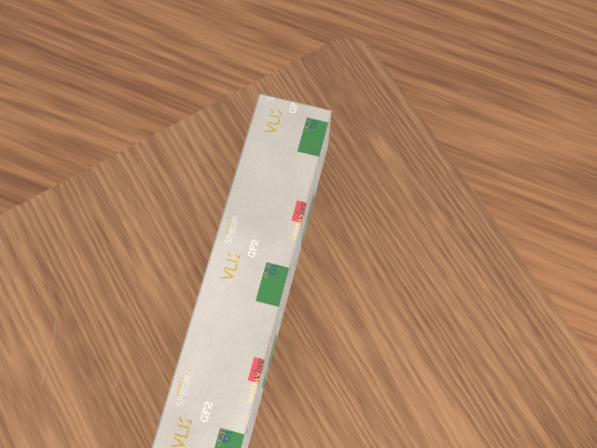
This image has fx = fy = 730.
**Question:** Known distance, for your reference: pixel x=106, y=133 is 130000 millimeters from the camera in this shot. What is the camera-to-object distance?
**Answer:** 130000 millimeters can't be right. It looks like about 427 millimeters.

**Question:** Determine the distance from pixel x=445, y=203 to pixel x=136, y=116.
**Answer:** 186 millimeters

